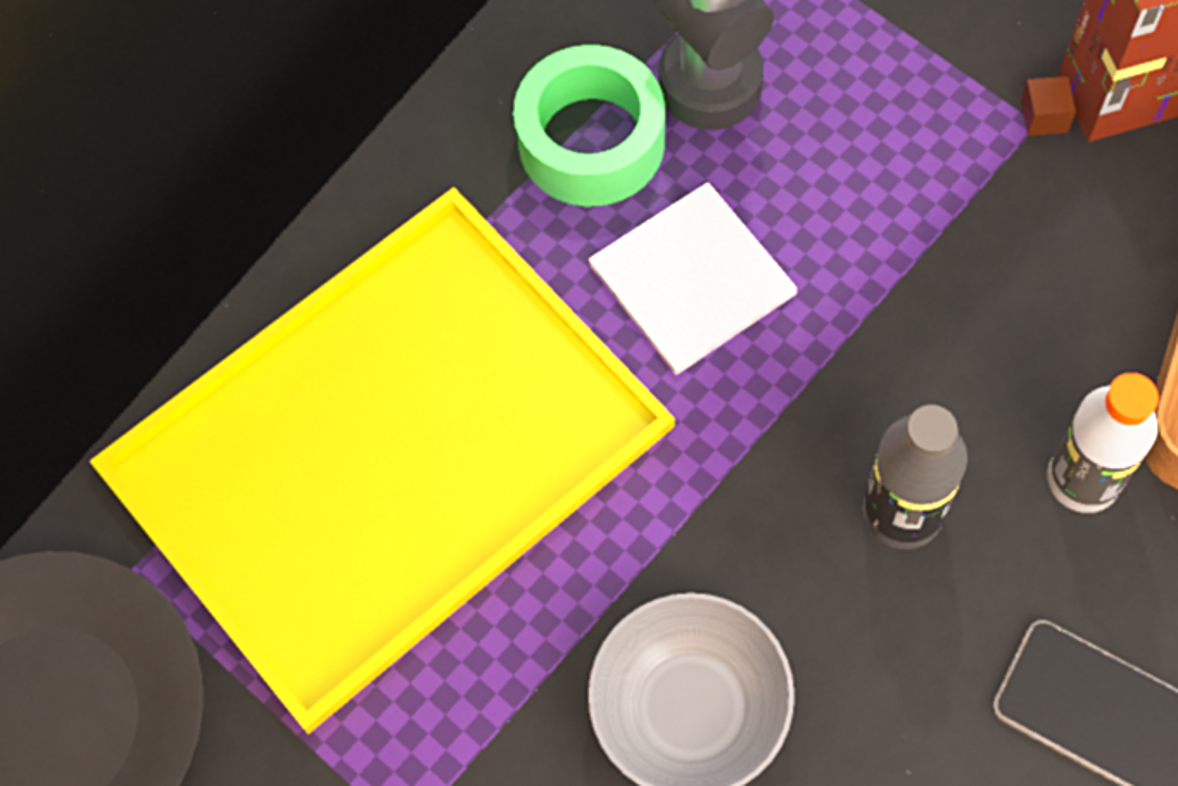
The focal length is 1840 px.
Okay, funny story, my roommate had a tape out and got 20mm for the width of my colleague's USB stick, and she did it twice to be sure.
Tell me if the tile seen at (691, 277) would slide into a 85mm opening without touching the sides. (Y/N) N.
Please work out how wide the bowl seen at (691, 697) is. I'd put it at 129mm.
